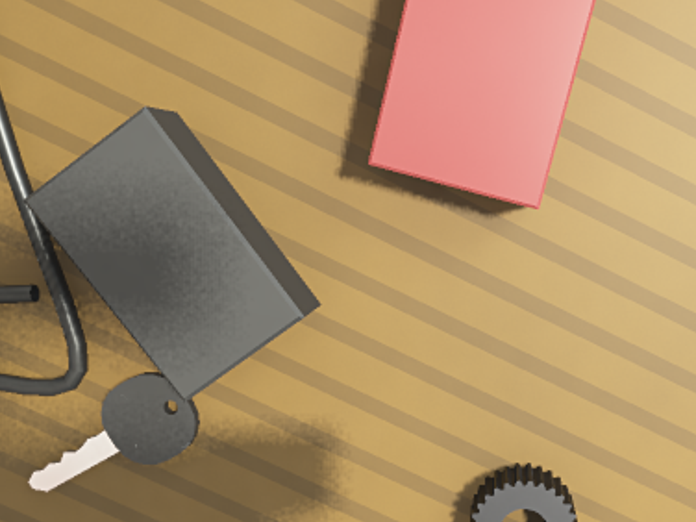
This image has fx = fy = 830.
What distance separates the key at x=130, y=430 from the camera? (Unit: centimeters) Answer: Estimated at 24.2 cm.
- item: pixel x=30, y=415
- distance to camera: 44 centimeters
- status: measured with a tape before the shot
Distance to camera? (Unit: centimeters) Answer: 44 cm, going by the figure you gave.
